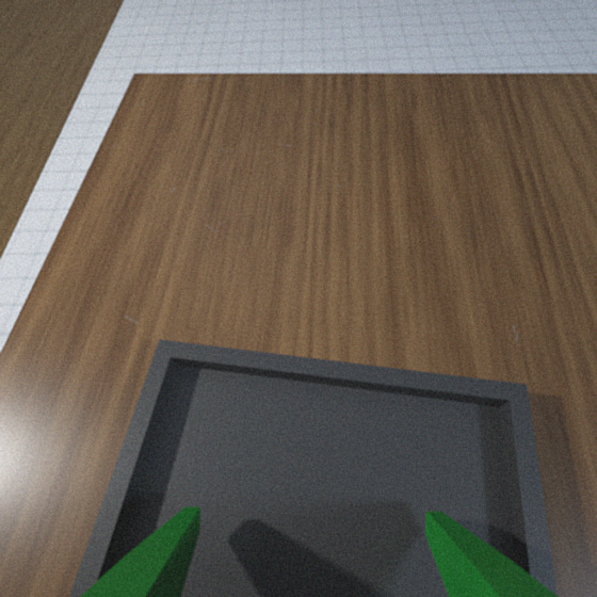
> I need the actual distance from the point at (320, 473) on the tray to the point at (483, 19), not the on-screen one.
About 389 mm
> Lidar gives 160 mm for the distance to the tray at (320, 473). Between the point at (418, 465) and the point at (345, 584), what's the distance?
About 50 mm
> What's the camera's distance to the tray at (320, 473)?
160 mm
